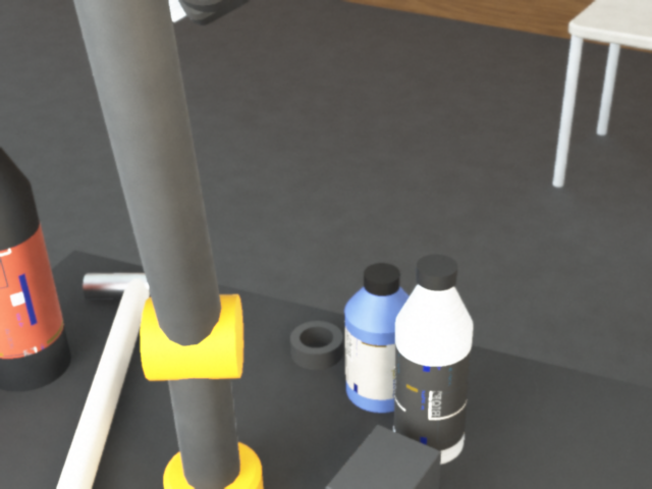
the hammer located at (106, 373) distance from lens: 78.8 cm
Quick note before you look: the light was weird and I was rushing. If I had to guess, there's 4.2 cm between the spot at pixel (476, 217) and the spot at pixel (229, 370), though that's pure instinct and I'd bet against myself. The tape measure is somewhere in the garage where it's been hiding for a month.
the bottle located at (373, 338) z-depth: 73 cm
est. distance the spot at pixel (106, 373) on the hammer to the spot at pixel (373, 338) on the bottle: 24.4 cm
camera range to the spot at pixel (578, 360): 185.1 cm
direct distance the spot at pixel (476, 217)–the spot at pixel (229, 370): 182.3 cm
